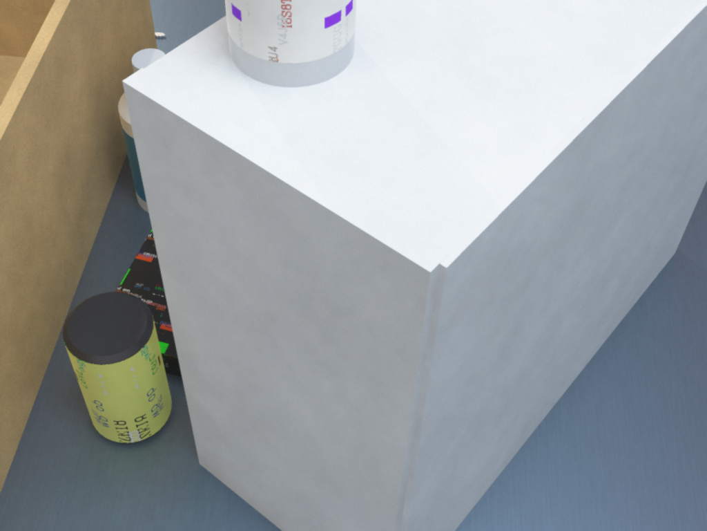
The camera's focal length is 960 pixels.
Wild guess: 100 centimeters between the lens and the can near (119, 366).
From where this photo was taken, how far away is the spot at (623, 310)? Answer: 85.1 centimeters.
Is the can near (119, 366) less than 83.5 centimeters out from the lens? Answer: Yes.
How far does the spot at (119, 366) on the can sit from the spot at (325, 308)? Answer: 27.2 centimeters.
